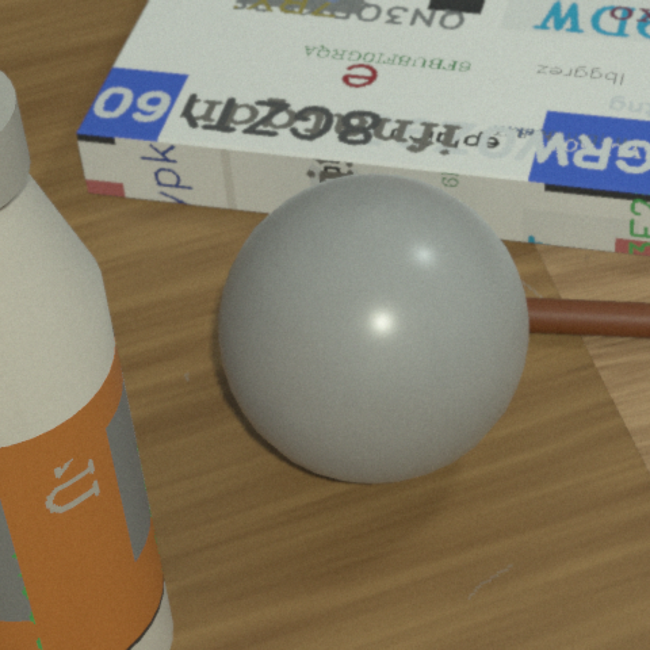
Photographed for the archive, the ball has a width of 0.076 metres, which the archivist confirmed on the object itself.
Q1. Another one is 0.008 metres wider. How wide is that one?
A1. It works out to 0.084 metres.

